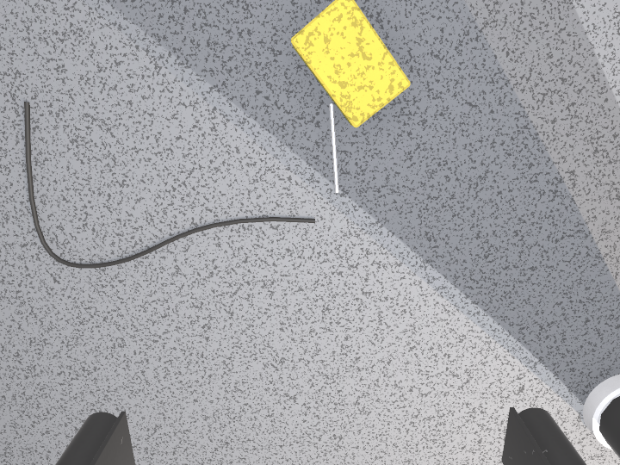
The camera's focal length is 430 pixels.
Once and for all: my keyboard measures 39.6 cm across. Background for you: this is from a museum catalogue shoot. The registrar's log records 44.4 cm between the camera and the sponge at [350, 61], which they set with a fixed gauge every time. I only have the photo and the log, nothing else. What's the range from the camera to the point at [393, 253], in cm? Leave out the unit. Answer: 55.9
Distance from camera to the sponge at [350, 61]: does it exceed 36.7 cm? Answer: yes
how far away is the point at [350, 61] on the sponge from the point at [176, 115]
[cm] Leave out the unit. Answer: 21.3
